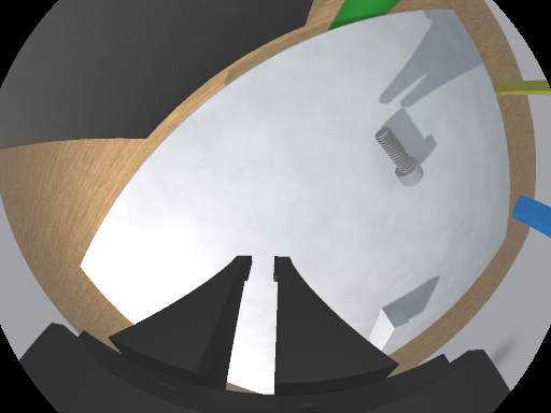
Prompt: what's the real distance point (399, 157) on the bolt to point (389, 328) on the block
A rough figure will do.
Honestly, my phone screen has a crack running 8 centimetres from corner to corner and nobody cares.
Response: roughly 26 centimetres

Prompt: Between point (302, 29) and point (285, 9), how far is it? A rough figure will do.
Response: roughly 24 centimetres

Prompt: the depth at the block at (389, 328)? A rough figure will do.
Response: roughly 22 centimetres

